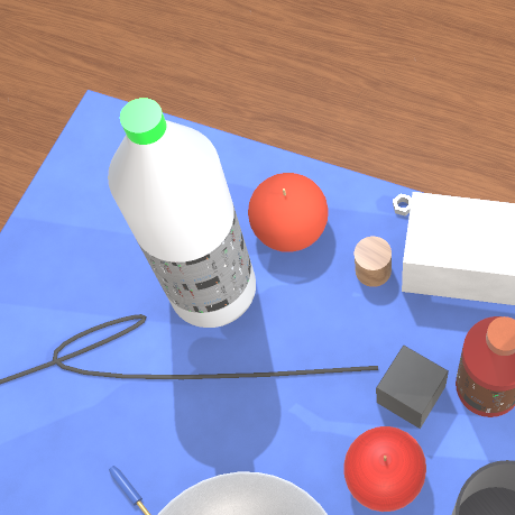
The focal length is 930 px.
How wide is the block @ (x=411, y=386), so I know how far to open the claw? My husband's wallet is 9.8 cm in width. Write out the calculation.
Depth ≈ 84.6 cm
Edges: (387, 371), (436, 401)
Span in pixels = √((436 − 387)² + (401 − 371)²) = 57 px
Physical span = depth × span in pixels / focal length = 84.6 × 57 / 930 = 5.2 cm
